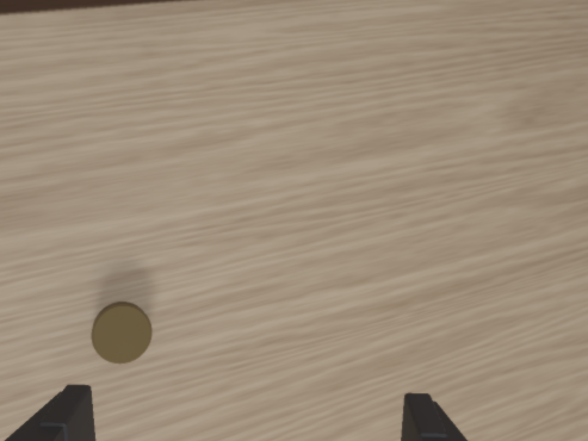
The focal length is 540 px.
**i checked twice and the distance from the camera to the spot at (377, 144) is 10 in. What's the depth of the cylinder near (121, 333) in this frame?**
Measured from the camera, the cylinder near (121, 333) is 7.6 in away.

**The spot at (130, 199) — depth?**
The camera is separated from the spot at (130, 199) by 8.4 in.

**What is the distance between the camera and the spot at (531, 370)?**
The z-distance from the camera to the spot at (531, 370) is 10.7 in.

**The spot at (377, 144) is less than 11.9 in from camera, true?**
yes

